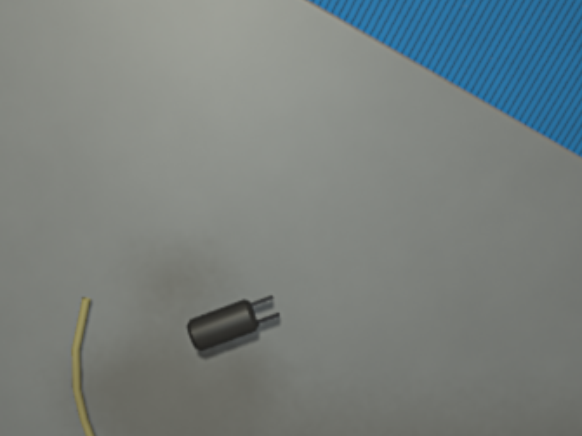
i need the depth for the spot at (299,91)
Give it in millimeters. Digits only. 370
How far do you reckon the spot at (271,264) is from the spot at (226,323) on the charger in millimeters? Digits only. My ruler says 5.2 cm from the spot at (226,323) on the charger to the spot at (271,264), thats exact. 52
